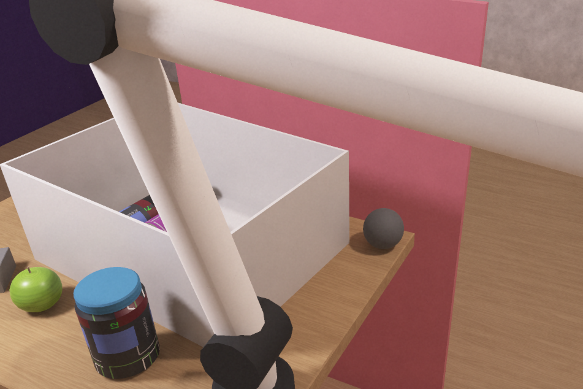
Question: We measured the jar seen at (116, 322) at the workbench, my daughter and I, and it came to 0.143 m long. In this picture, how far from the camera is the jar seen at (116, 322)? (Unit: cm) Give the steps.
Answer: True size = 14.3 cm (your figure)
Opposite edges: (102, 269), (129, 376)
Apparent size = √((129 − 102)² + (376 − 269)²) = 110 px
Focal length ≈ 580 px
Distance from the camera = focal length × true size ÷ apparent size = 580 × 14.3 ÷ 110 = 75.4 cm
